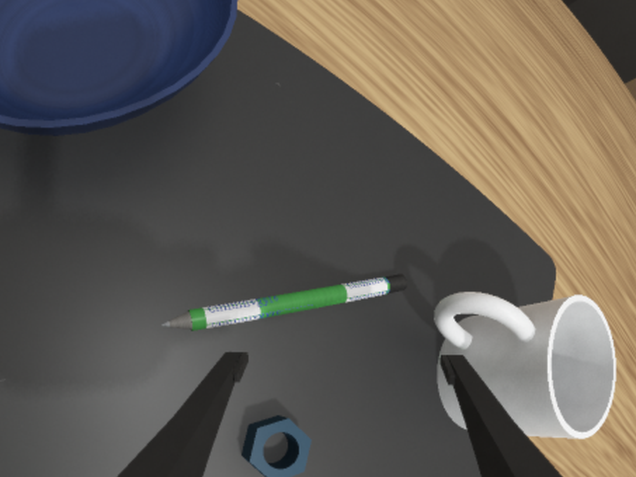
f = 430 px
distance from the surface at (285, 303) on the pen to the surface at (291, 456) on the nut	3 inches
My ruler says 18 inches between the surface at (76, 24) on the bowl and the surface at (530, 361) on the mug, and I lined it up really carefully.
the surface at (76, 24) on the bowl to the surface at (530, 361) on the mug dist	18 inches
